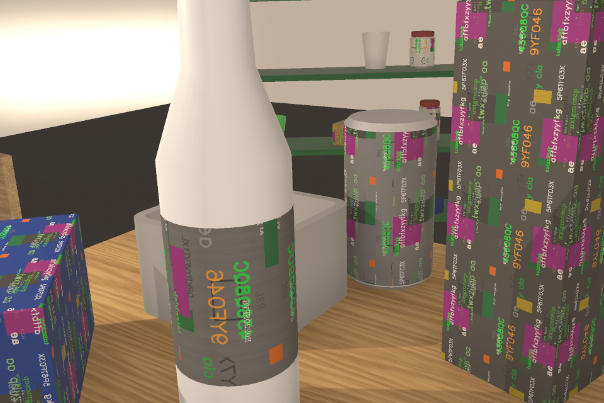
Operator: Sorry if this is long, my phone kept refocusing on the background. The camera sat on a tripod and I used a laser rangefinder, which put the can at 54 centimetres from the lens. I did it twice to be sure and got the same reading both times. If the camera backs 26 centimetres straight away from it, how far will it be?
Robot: 80 centimetres
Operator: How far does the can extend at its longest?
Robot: approx. 16.1 centimetres
